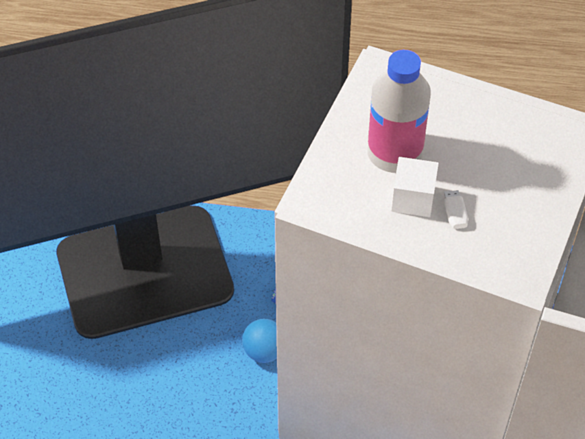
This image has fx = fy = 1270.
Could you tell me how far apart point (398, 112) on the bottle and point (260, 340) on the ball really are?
about 20.9 inches
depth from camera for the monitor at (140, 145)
about 59.8 inches
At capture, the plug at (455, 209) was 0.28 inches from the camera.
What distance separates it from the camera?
It looks closer to 47.4 inches, so I'd double-check that 0.28 inches.
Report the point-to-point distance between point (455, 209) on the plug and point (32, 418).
about 27 inches
